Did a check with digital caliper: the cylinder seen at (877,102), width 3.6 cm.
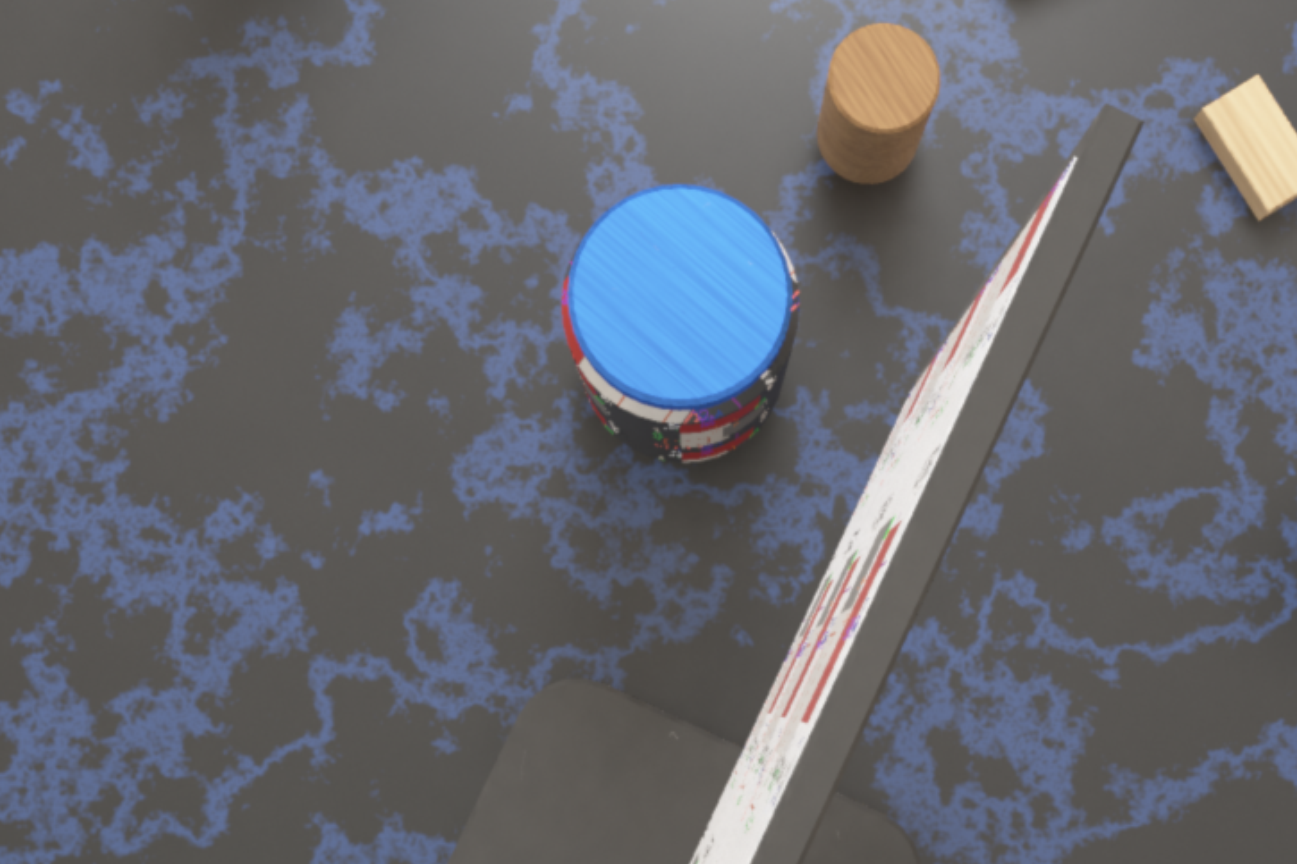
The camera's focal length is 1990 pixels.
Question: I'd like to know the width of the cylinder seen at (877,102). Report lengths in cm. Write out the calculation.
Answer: Real size ~ 3.6 cm (from the question)
No estimate is needed, so the answer is 3.6 cm.
